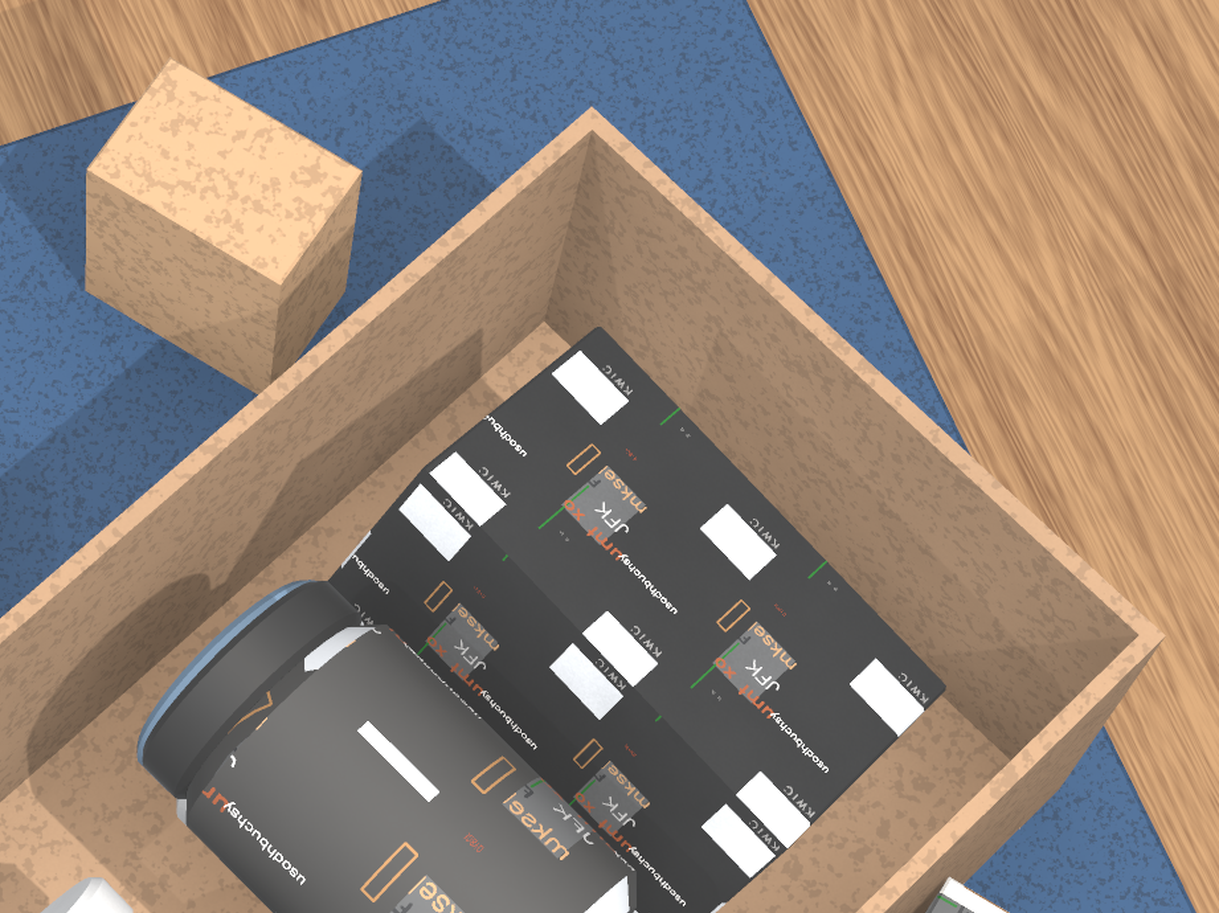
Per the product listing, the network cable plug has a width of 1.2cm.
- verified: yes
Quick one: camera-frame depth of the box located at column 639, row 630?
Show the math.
Actual span ≈ 9.0 cm
Opposite edges: (512, 747), (769, 501)
Span in pixels = √((769 − 512)² + (747 − 501)²) = 356 px
Focal length ≈ 4160 px
Depth = focal length × actual span ÷ span in pixels = 4160 × 9.0 ÷ 356 = 105.2 cm
